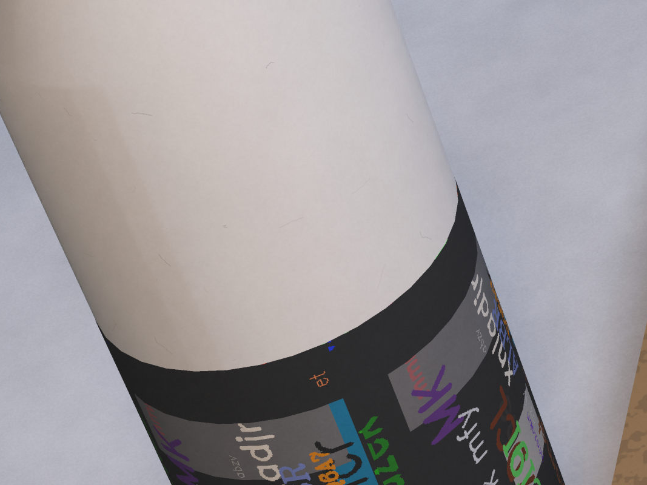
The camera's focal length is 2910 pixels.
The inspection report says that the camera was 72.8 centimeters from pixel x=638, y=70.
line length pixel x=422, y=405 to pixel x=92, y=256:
6.2 centimeters
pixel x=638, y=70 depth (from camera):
72.8 centimeters
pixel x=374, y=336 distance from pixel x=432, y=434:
2.5 centimeters
